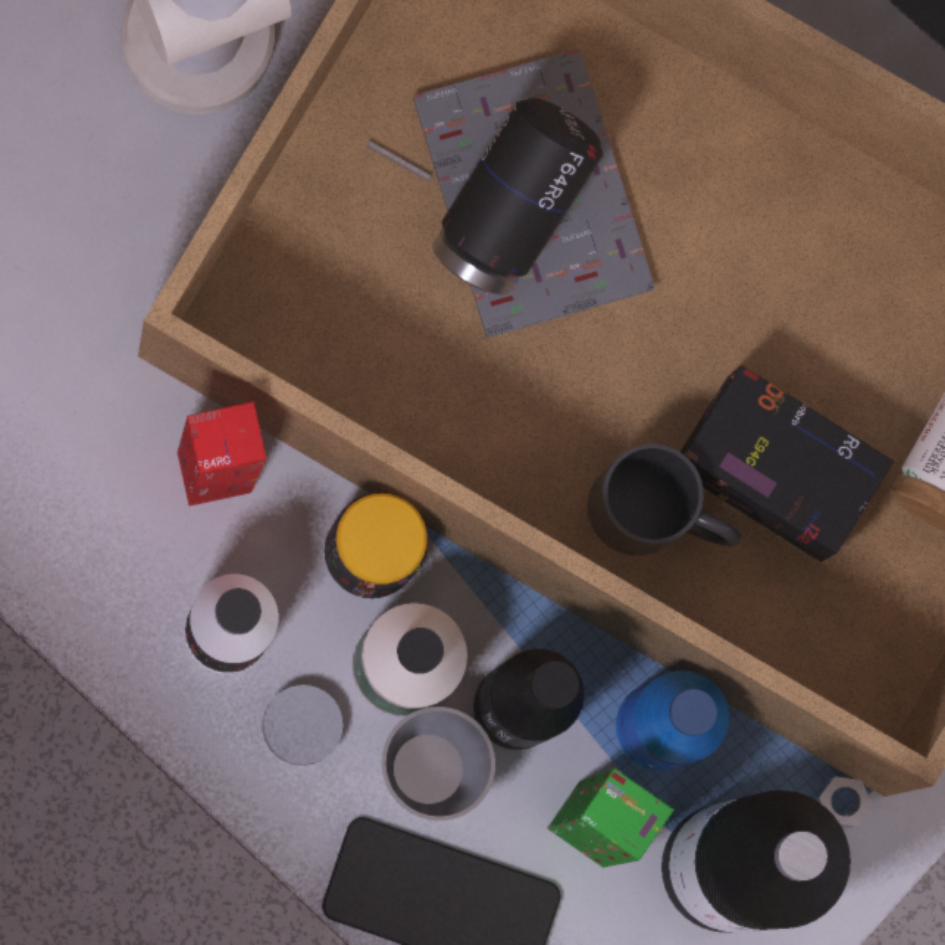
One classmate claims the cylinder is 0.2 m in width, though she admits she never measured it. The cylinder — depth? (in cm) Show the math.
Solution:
Actual size ≈ 5.5 cm
Edges: (274, 753), (330, 697)
Apparent size = sqrt((330 - 274)^2 + (753 - 697)^2) = 79 px
Focal length ≈ 4410 px
Distance from the camera = focal length * actual size / apparent size = 4410 * 5.5 / 79 = 307.0 cm
